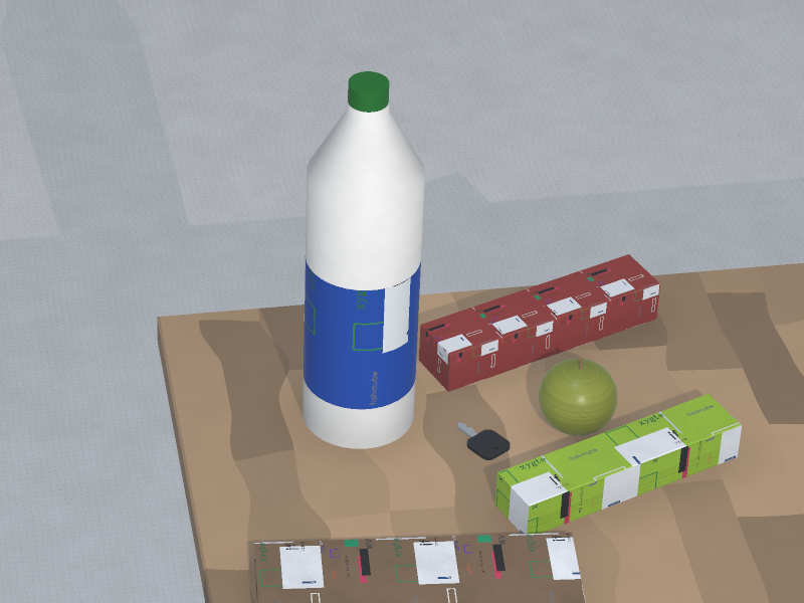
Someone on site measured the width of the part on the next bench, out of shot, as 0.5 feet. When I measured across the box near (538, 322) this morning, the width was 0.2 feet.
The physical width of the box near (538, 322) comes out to 0.2 feet.
